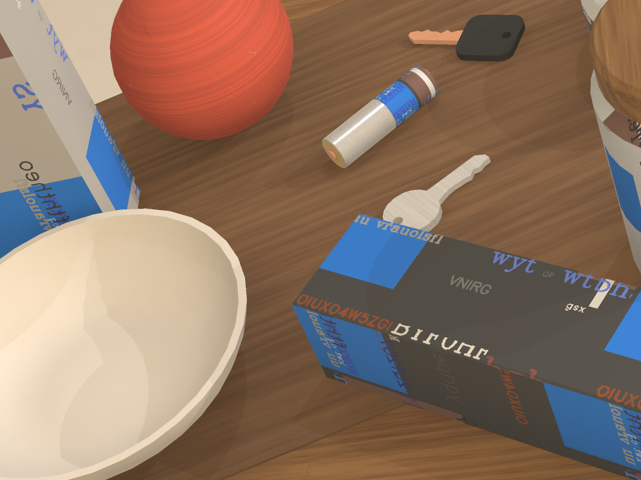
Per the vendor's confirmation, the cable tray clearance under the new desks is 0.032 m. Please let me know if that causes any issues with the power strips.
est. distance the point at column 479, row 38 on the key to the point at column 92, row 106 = 0.159 m
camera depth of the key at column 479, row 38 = 0.683 m
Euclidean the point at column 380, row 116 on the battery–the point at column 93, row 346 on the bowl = 0.142 m
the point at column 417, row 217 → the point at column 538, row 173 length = 0.048 m
